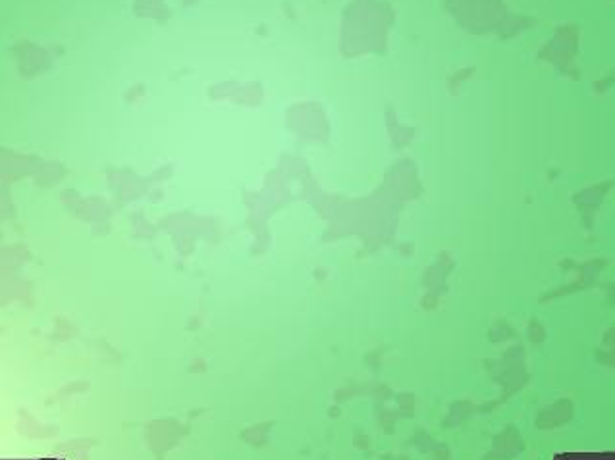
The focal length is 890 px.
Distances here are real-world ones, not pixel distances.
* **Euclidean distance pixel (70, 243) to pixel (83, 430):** 3 centimetres
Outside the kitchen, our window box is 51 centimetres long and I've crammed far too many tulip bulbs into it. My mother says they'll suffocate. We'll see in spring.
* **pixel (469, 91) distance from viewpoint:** 11 centimetres
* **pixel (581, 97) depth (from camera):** 12 centimetres
